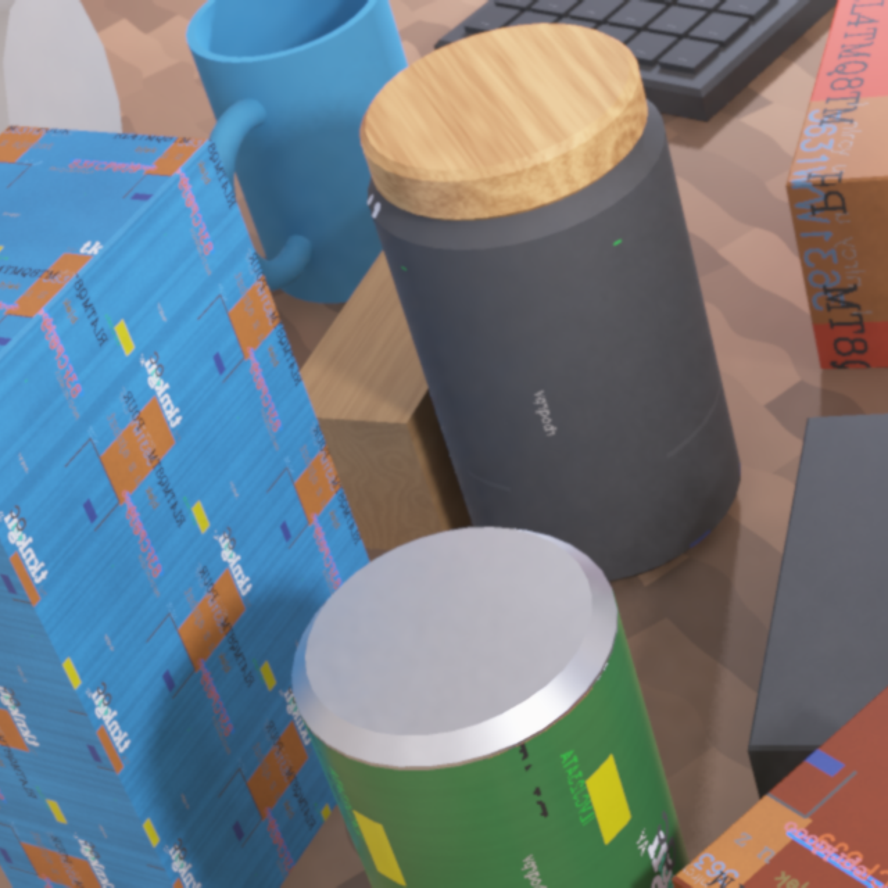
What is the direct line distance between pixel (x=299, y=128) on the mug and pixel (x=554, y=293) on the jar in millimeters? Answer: 196 mm
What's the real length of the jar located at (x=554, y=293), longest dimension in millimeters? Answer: 152 mm
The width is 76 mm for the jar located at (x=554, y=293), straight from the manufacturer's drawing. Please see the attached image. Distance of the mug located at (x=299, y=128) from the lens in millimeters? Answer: 727 mm
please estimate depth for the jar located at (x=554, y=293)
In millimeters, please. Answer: 558 mm
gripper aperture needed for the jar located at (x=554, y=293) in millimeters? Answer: 76 mm
